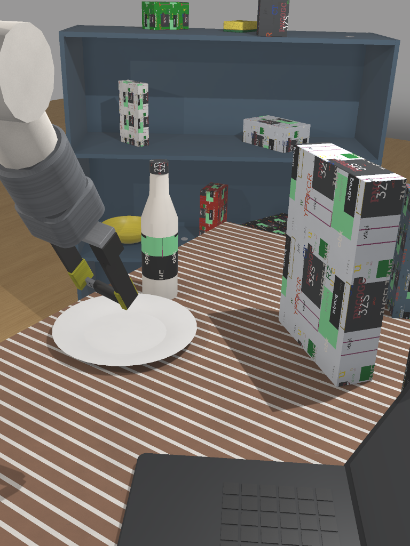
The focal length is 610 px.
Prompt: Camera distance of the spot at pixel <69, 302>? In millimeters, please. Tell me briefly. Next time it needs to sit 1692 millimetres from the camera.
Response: Roughly 2285 millimetres from the viewpoint.

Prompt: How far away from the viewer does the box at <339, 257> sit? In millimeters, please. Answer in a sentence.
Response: I'd say 765 millimetres.

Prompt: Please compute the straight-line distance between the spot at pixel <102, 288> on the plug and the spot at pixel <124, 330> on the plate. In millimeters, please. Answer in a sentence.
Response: The distance is about 308 millimetres.

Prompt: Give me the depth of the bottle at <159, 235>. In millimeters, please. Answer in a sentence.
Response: That's 967 millimetres.

